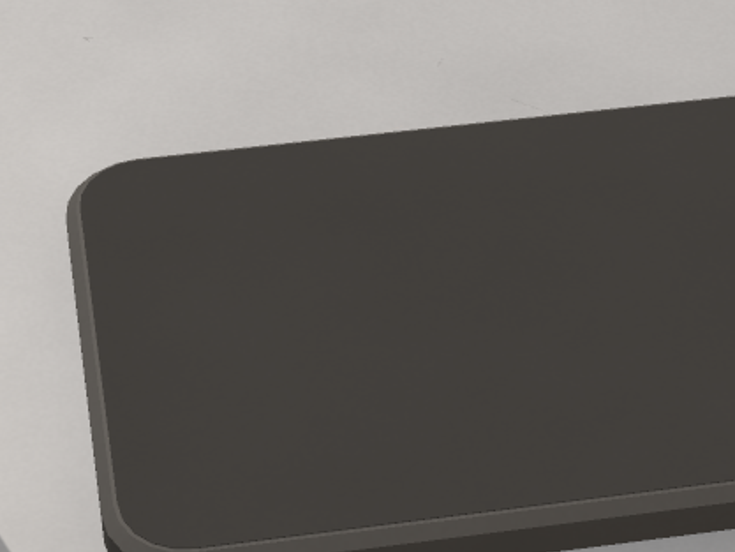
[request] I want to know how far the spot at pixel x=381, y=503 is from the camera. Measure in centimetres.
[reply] ~31 cm
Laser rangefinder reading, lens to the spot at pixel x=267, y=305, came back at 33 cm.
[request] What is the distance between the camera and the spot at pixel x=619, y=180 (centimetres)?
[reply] ~35 cm
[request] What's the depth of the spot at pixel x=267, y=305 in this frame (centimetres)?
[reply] 33 cm
